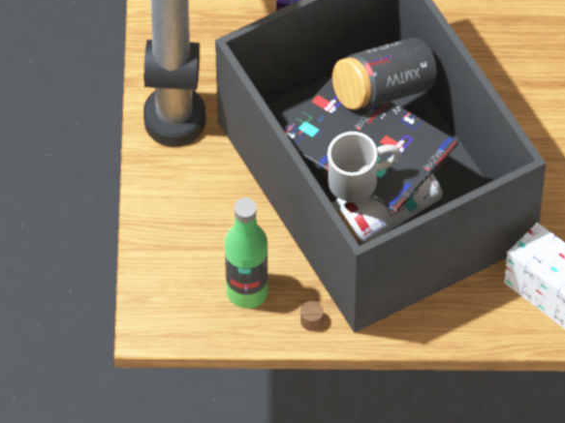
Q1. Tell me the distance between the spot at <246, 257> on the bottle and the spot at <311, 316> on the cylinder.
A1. roughly 0.15 meters

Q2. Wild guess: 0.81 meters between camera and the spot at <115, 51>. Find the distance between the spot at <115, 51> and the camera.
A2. Approximately 6.57 meters.

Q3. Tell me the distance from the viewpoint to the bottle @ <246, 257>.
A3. Close to 5.24 meters.

